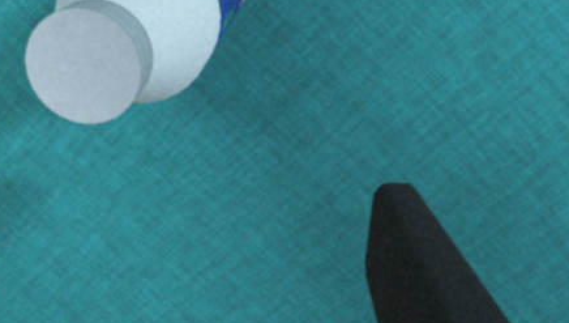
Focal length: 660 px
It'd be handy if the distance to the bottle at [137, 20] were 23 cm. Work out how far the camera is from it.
16.8 cm
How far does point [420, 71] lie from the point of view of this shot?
31.7 cm
